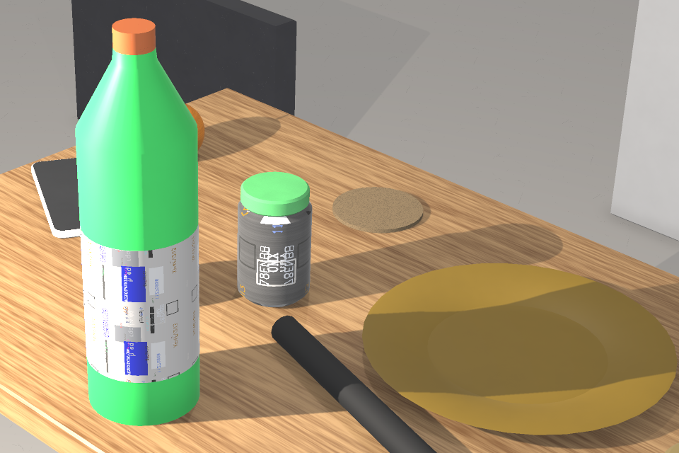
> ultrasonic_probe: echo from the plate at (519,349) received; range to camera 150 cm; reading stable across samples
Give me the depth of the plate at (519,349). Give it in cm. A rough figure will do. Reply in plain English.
The depth is 150 cm.
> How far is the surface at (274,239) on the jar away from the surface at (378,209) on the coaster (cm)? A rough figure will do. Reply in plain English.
26 cm
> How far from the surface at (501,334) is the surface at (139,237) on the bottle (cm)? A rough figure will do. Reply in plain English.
It comes to 42 cm.
